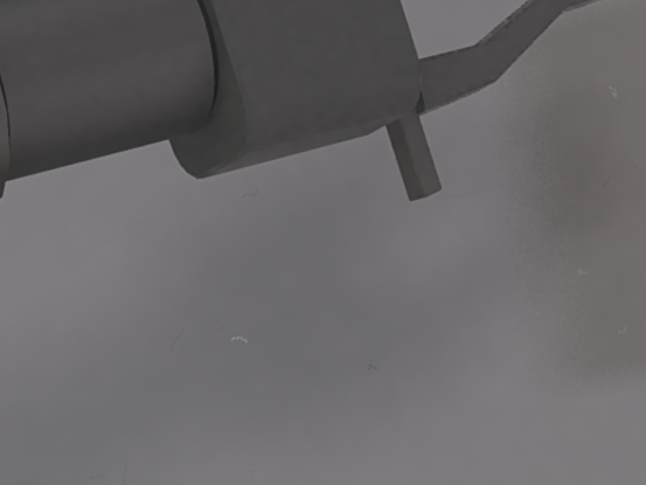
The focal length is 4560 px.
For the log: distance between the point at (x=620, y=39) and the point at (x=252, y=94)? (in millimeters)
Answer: 194 mm
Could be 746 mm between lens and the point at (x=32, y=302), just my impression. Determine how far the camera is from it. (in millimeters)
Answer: 1311 mm
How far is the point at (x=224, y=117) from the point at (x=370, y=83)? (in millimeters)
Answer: 39 mm
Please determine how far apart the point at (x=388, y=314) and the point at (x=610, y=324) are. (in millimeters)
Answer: 64 mm
